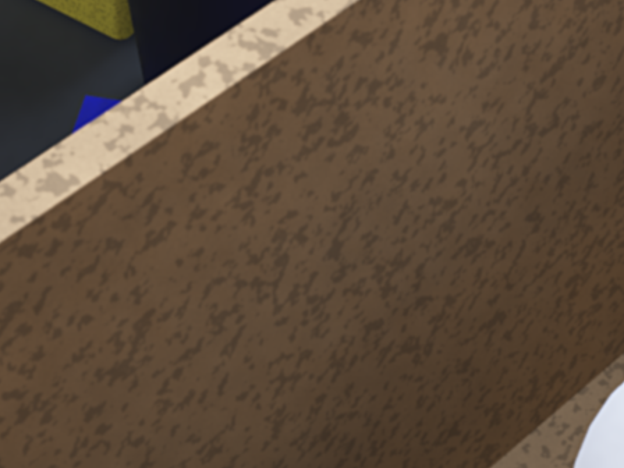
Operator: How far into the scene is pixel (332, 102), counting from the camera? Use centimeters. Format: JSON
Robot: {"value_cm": 42.4}
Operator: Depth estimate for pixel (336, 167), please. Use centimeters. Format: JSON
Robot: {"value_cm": 44}
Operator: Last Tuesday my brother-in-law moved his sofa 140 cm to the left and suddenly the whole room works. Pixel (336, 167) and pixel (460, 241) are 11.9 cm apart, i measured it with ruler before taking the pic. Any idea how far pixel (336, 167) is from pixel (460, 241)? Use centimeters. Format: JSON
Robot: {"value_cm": 11.9}
